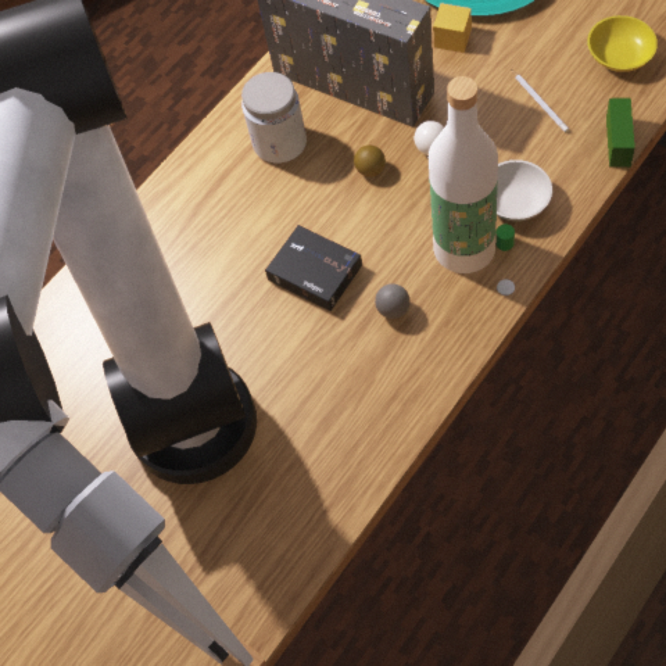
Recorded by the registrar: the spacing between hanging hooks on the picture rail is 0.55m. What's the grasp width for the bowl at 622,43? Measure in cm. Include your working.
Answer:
Depth ≈ 160.2 cm
Edges: (600, 21), (643, 64)
Size in the image = √((643 - 600)² + (64 - 21)²) = 61 px
Focal length ≈ 1200 px
Physical size = depth · size in the image / focal length = 160.2 · 61 / 1200 = 8.1 cm
